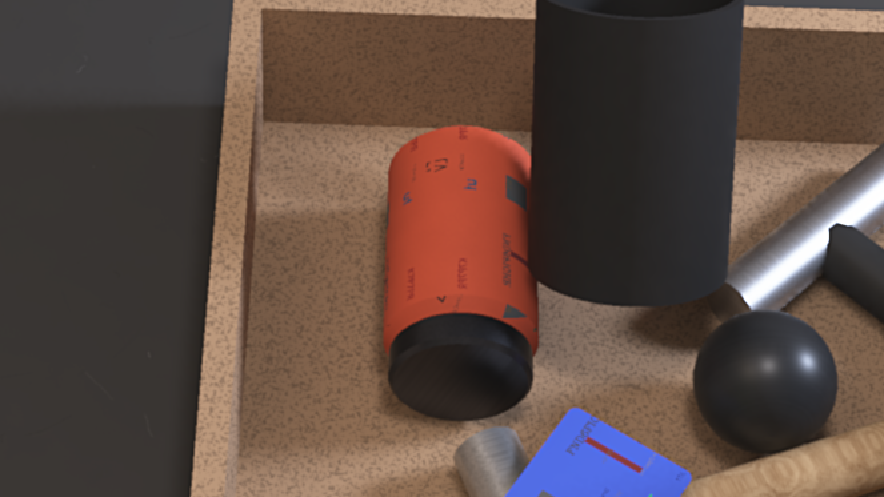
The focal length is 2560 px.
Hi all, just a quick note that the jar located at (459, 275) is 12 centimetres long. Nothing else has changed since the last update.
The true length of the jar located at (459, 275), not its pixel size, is 12 centimetres.
